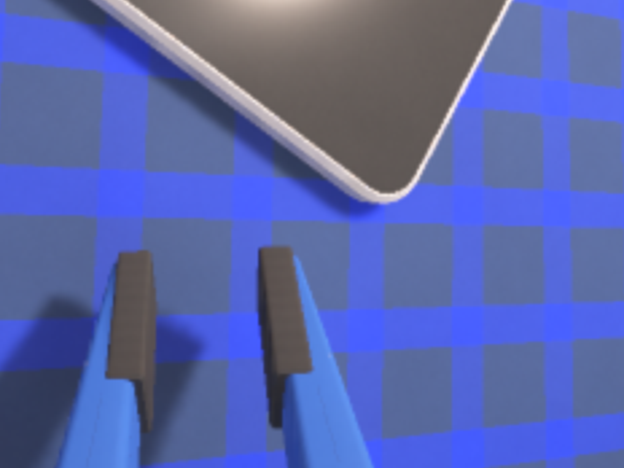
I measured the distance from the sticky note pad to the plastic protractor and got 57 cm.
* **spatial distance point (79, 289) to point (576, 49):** 14.9 cm
